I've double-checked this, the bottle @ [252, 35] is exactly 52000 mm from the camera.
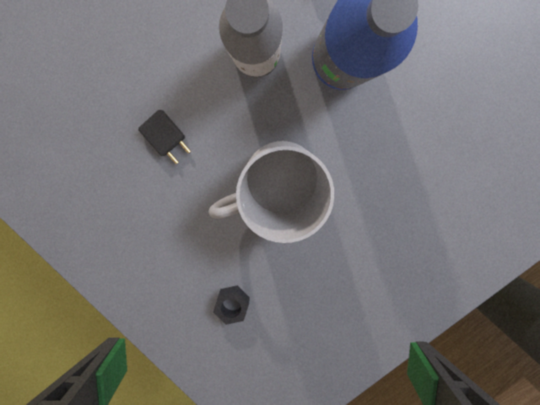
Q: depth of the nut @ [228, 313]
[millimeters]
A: approx. 469 mm
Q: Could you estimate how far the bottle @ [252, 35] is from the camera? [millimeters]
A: 52000 mm can't be right. It looks like about 274 mm.
